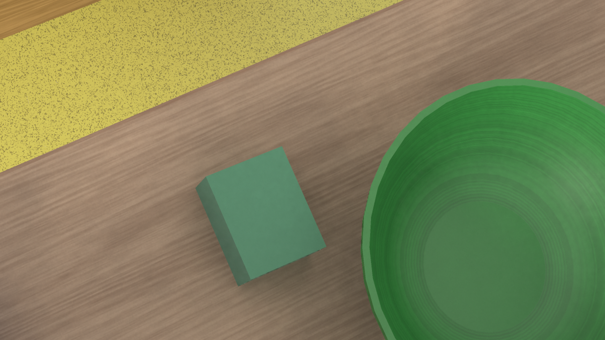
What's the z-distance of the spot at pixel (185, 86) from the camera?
Relative to the camera, the spot at pixel (185, 86) sits at a depth of 144.3 cm.

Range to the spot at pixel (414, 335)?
The depth of the spot at pixel (414, 335) is 50.1 cm.

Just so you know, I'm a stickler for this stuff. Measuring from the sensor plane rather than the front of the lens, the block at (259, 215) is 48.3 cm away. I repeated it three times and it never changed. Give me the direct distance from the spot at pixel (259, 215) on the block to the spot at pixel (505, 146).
The segment joining the spot at pixel (259, 215) on the block and the spot at pixel (505, 146) has a length of 12.2 cm.

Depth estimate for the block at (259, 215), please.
Along the camera's viewing axis, the block at (259, 215) is 48.3 cm out.

